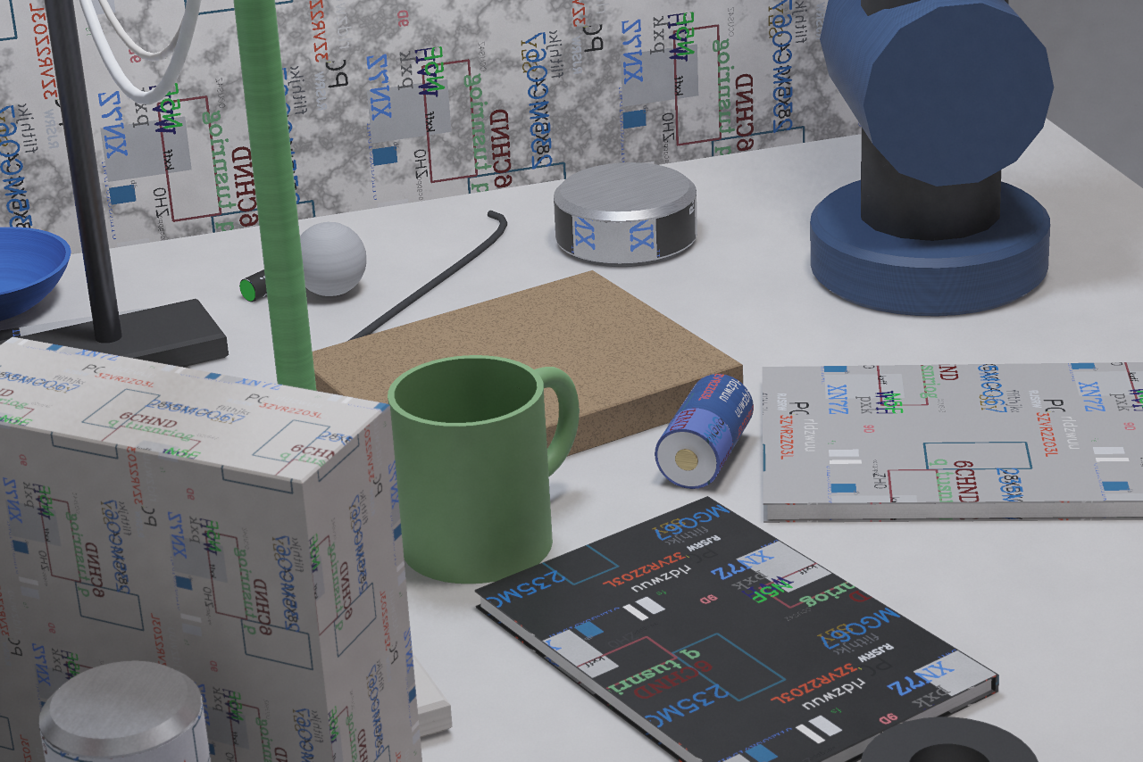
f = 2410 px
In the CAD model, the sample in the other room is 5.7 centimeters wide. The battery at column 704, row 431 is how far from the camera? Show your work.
Physical size ≈ 3.2 cm
Opposite edges: (677, 413), (732, 449)
Apparent size = √((732 - 677)² + (449 - 413)²) = 66 px
Distance from the camera = focal length · physical size / apparent size = 2410 · 3.2 / 66 = 116.8 cm
